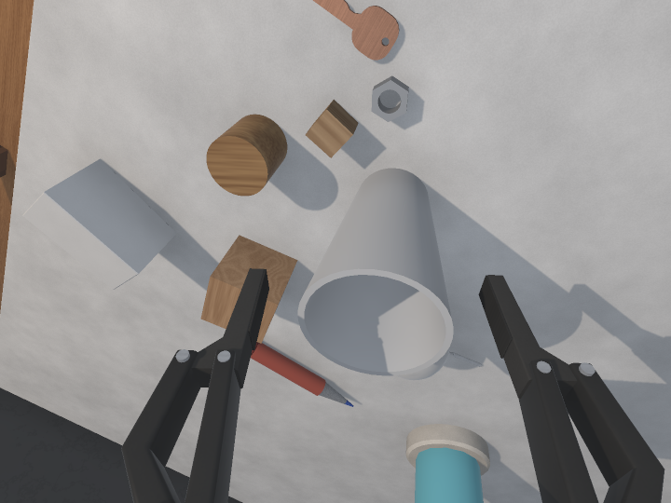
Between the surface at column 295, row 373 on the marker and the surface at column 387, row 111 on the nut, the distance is 269 mm.
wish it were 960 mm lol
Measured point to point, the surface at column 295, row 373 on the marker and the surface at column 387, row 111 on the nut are 269 mm apart.
